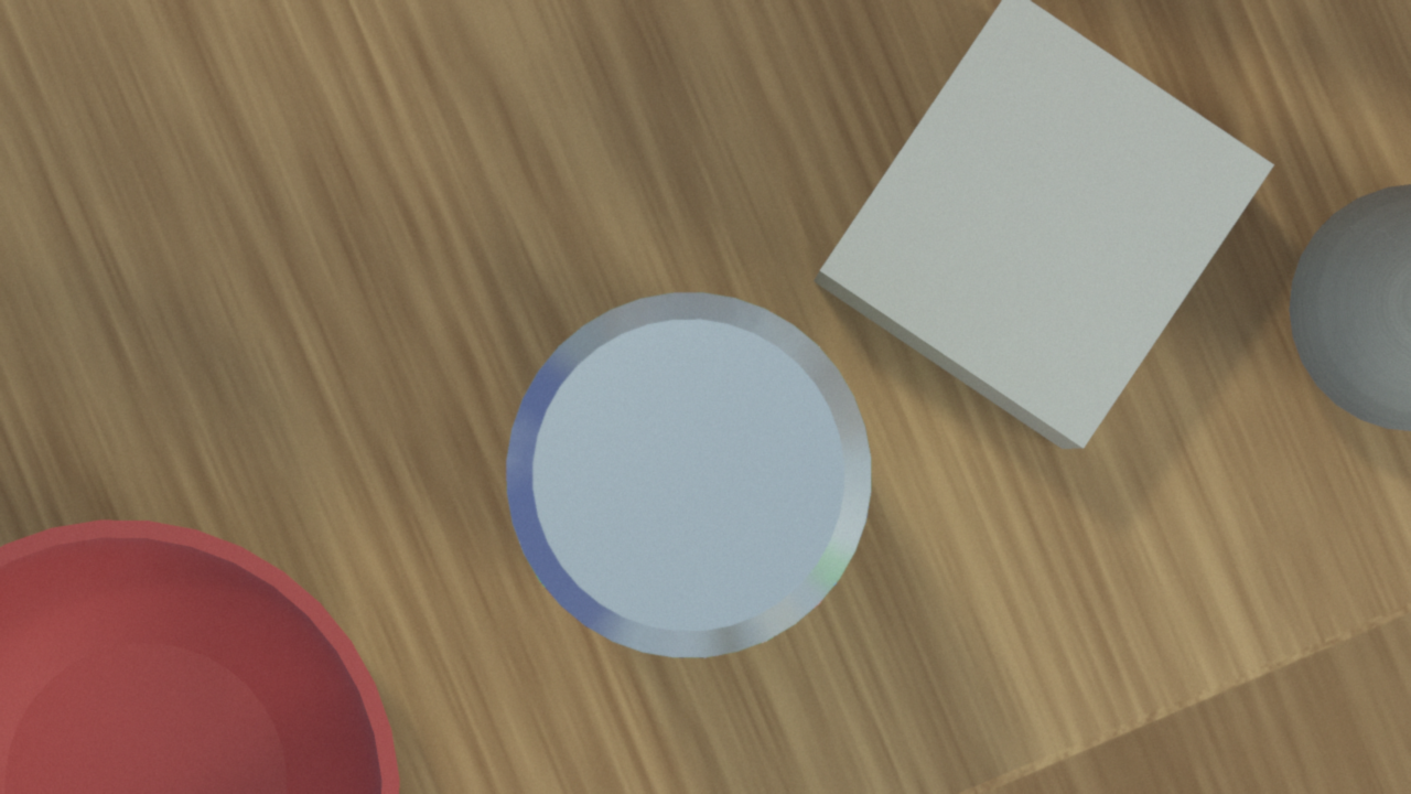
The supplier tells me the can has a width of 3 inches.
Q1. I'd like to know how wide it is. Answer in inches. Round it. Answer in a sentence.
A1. That's given as 3 inches.

